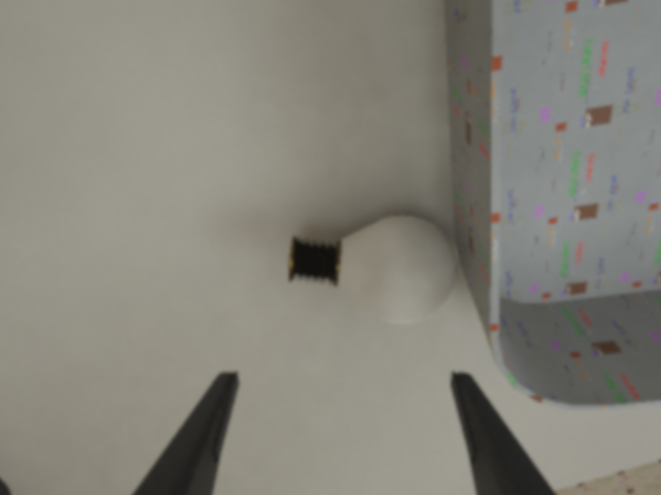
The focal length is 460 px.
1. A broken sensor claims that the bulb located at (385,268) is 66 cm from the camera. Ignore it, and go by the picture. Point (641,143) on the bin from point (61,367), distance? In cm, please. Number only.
39.2
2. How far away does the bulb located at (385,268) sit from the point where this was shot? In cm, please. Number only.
22
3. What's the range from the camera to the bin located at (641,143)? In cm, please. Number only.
23.1
